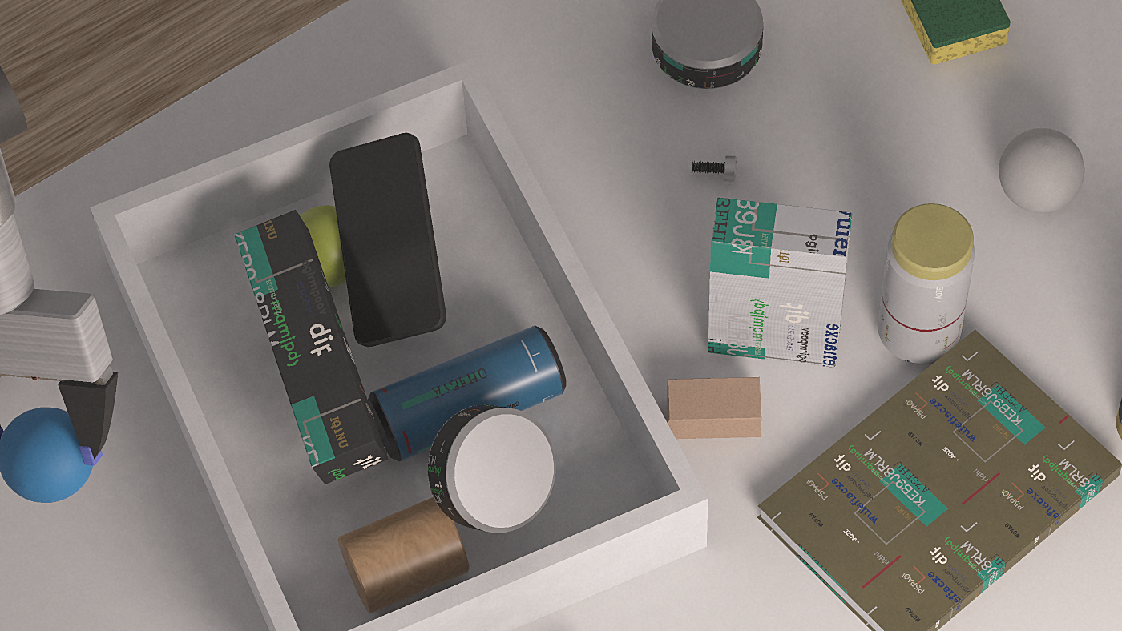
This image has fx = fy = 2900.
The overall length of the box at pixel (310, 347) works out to 0.2 m.
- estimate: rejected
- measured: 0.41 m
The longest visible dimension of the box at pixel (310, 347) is 0.41 m.
